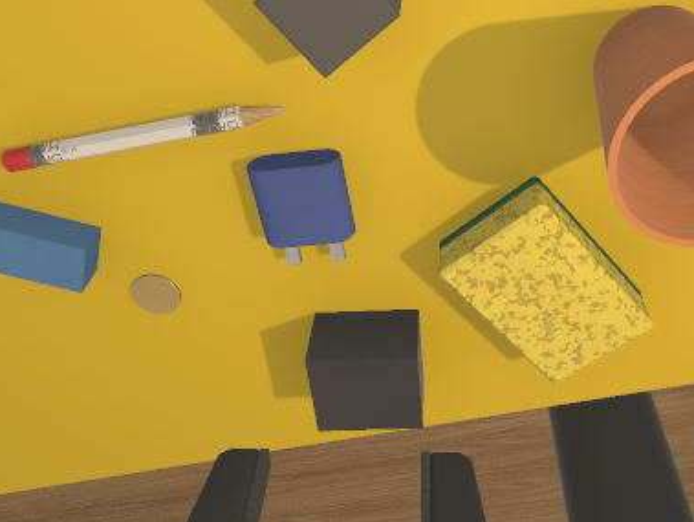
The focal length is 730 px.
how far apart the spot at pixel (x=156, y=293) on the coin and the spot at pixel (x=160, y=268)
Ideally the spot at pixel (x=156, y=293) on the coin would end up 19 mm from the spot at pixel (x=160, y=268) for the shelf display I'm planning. About 16 mm.
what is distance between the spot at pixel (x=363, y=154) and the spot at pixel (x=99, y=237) About 141 mm.
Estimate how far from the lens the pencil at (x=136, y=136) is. About 334 mm.
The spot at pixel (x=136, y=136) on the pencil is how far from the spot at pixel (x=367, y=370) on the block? About 155 mm.
